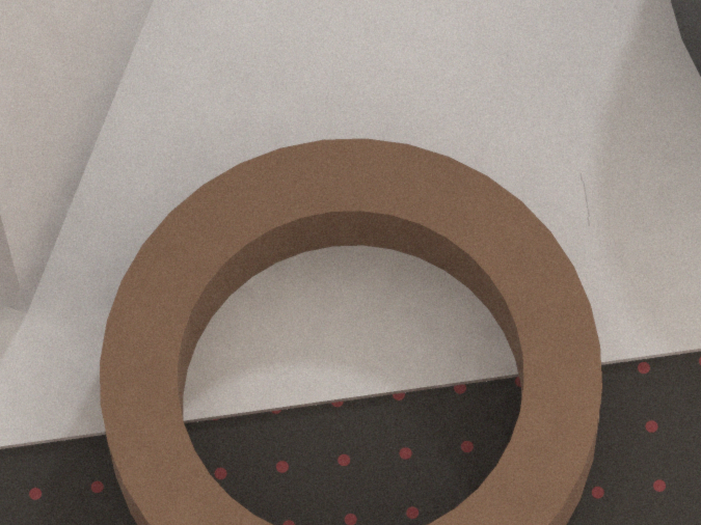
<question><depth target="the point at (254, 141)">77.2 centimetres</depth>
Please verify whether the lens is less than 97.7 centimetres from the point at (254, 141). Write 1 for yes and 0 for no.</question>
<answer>1</answer>
